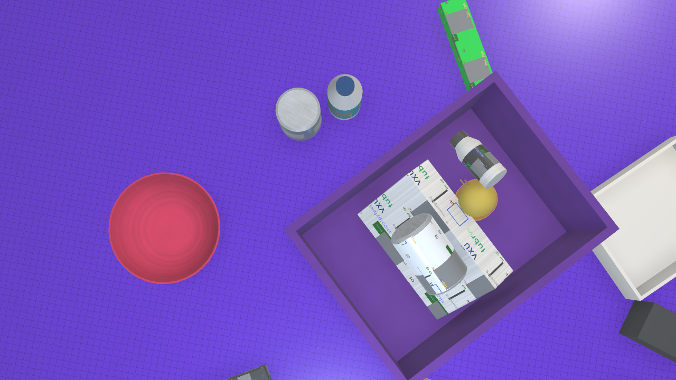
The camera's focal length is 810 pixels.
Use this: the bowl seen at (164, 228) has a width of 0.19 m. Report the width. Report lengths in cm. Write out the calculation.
True span ≈ 19.0 cm (your figure)
So the width is 19.0 cm.
